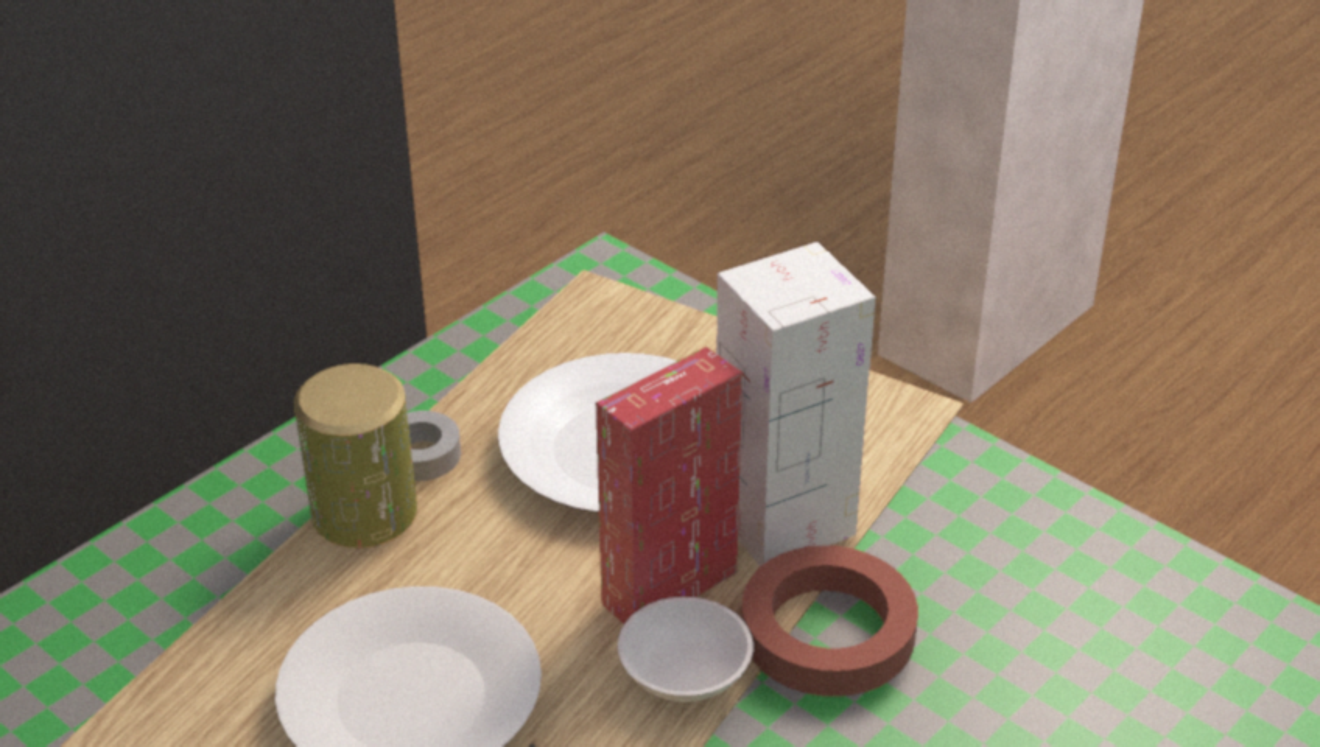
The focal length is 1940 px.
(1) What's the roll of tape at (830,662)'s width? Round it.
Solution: 0.1 metres wide.
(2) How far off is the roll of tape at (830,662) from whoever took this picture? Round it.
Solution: Depth: 1.2 metres.
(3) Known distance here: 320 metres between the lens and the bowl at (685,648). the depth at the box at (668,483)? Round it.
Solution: Depth: 1.2 metres.
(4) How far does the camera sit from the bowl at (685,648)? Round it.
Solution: It looks closer to 1.3 metres, so I'd double-check that 320 metres.
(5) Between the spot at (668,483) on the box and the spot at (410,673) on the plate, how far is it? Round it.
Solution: 0.2 metres
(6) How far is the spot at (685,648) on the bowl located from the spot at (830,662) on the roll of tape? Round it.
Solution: roughly 0.1 metres
